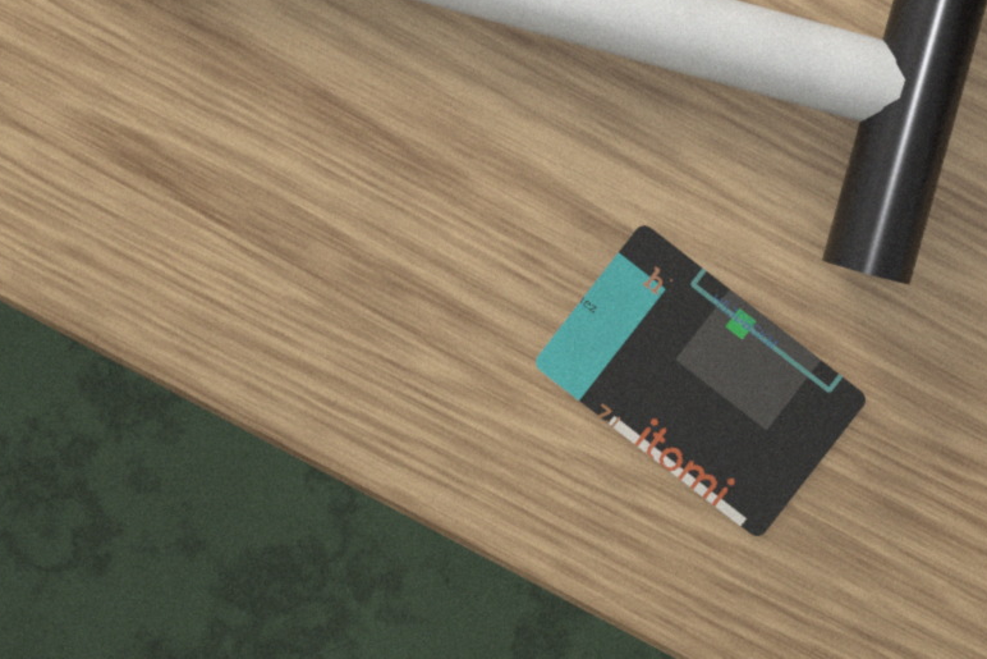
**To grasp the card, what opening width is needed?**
5 cm

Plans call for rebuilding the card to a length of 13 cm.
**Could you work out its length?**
9 cm

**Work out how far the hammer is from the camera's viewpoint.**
117 cm

